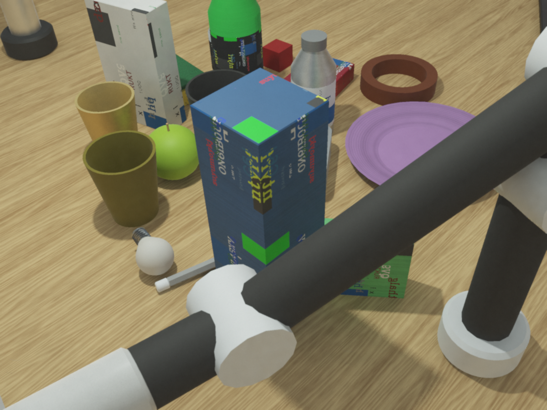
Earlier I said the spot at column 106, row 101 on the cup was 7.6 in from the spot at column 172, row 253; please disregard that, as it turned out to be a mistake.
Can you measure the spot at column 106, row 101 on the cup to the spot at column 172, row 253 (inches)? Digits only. 9.5
